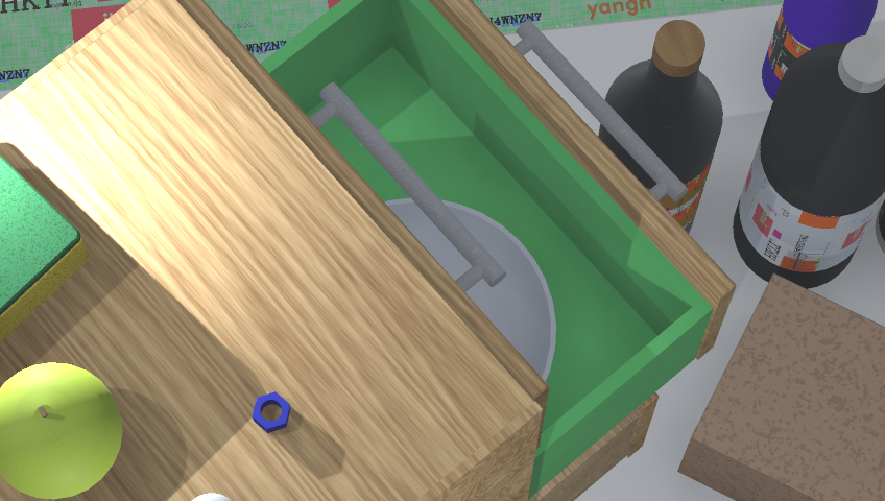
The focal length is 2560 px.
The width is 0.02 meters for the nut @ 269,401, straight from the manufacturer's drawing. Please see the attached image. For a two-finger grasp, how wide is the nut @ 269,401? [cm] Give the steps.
Actual size ≈ 2.0 cm, as given
Answer: 2.0 cm
